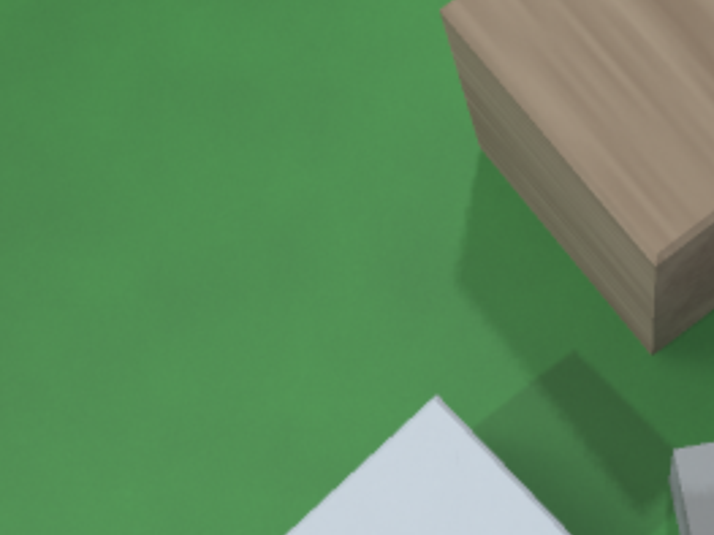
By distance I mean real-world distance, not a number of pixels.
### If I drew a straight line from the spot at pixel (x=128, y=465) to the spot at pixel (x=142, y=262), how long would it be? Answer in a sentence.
Measured in 3D, the distance from the spot at pixel (x=128, y=465) to the spot at pixel (x=142, y=262) is 43 mm.

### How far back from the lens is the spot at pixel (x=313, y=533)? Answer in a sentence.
The z-distance from the camera to the spot at pixel (x=313, y=533) is 216 mm.

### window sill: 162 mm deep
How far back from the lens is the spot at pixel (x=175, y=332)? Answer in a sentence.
The distance between the lens and the spot at pixel (x=175, y=332) is 272 mm.

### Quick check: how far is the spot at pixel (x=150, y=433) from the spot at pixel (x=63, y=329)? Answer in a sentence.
A string stretched from the spot at pixel (x=150, y=433) to the spot at pixel (x=63, y=329) would measure 30 mm.

